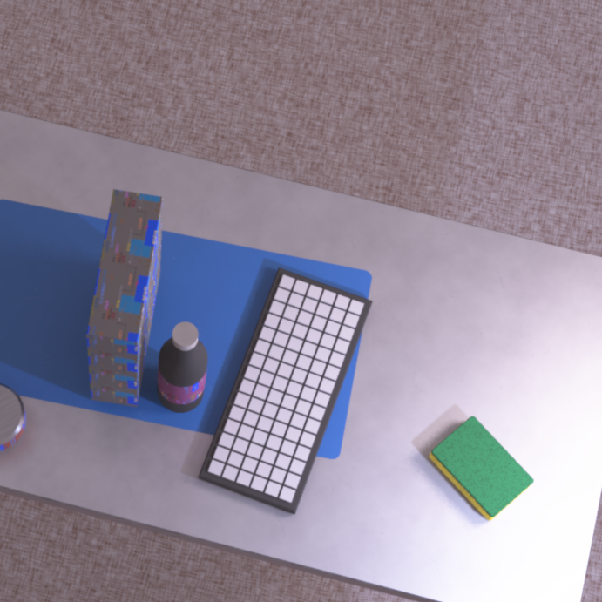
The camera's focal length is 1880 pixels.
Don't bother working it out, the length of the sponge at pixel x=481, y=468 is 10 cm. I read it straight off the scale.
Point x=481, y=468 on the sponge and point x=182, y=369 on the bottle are 37 cm apart.
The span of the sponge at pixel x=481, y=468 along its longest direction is 10 cm.
